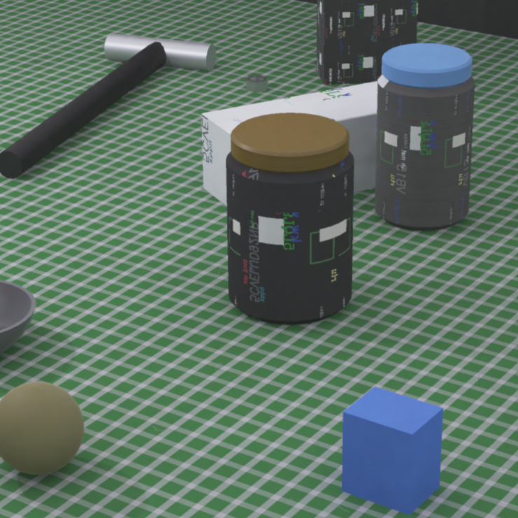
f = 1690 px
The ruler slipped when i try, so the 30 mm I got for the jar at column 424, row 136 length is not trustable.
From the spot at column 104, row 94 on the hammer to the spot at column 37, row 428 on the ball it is 640 mm.
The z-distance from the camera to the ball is 978 mm.
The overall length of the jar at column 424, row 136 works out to 145 mm.
